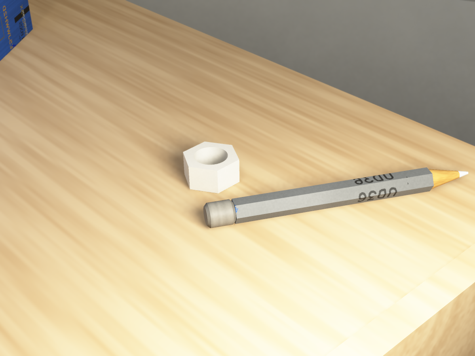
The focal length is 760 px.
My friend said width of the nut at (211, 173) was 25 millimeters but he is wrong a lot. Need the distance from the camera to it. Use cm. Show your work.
Physical size ≈ 2.0 cm
Edges: (184, 169), (238, 165)
Size in pixels = √((238 - 184)² + (169 - 165)²) = 54 px
Distance from the camera = focal length · physical size / size in pixels = 760 · 2.0 / 54 = 28.1 cm
